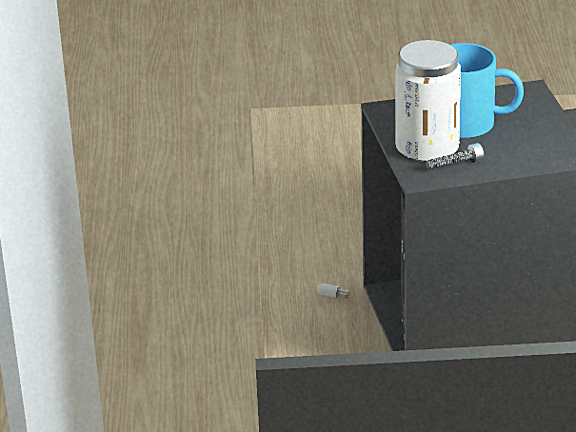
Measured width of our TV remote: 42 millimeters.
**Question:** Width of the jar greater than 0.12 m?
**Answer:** no

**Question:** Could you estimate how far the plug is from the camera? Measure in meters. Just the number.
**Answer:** 2.67

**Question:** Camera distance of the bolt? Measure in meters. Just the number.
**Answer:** 2.4

